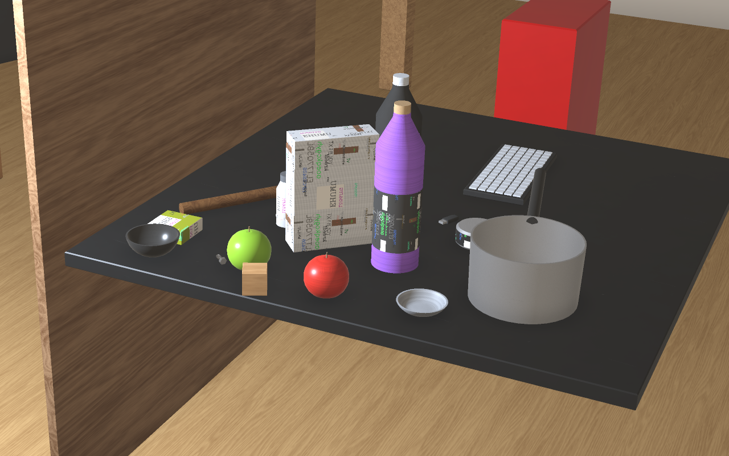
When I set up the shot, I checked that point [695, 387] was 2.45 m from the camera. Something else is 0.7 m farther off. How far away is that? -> 3.15 m
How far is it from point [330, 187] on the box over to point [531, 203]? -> 0.29 m
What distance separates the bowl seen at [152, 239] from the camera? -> 1.84 m
